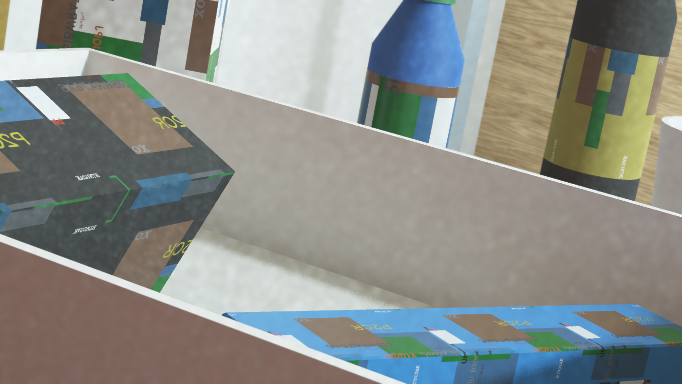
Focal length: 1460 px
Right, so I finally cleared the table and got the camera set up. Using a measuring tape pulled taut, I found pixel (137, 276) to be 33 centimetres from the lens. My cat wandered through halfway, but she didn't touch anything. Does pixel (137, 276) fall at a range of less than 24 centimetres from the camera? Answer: No.
